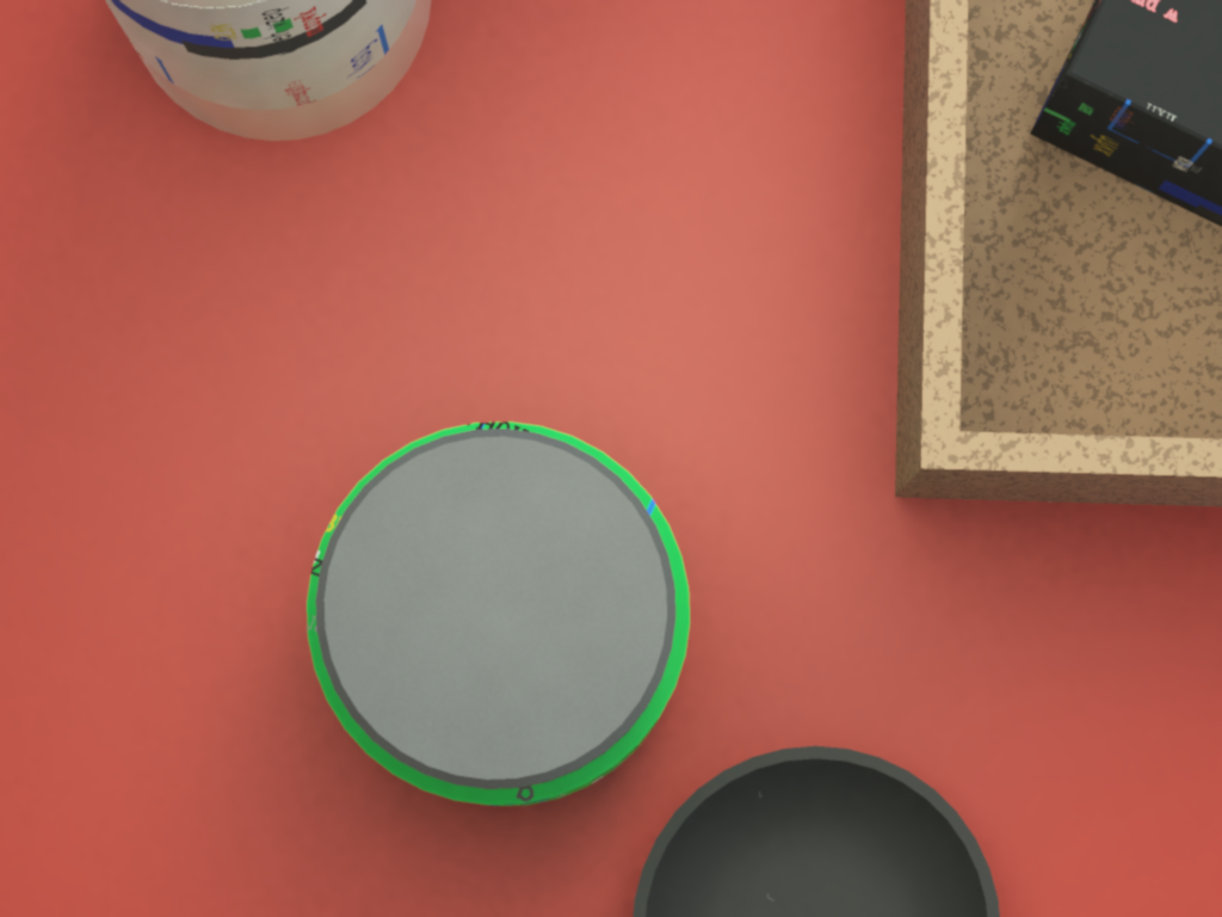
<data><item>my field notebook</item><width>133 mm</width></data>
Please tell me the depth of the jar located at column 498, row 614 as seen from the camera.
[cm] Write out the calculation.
Real size ≈ 8.5 cm
Endpoints: (318, 553), (678, 673)
Apparent size = √((678 - 318)² + (673 - 553)²) = 379 px
Focal length ≈ 3700 px
Depth = focal length · real size / apparent size = 3700 · 8.5 / 379 = 83.0 cm
